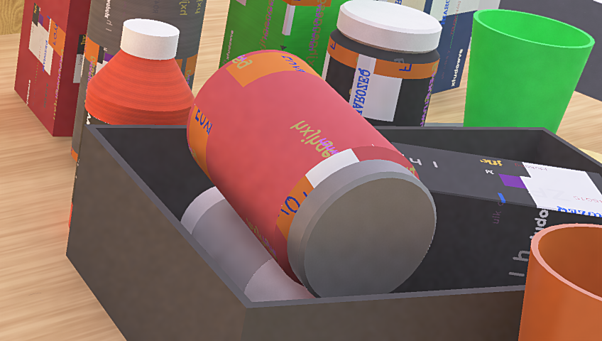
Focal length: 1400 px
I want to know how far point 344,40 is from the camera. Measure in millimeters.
approximately 847 millimetres

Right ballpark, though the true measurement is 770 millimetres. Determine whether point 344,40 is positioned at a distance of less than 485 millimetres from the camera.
no

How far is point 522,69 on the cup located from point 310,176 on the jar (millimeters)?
approximately 371 millimetres

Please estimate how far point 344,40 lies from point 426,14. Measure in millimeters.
approximately 56 millimetres

